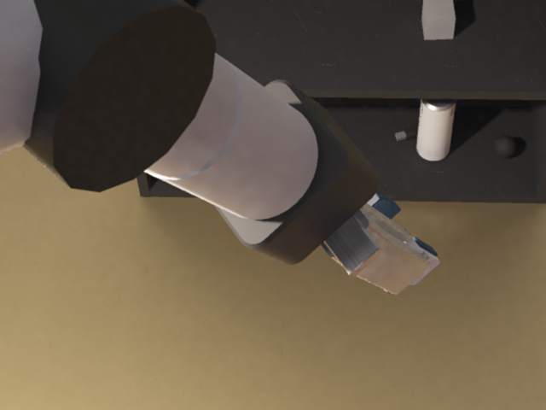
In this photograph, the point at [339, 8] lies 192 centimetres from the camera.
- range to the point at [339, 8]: 192 centimetres
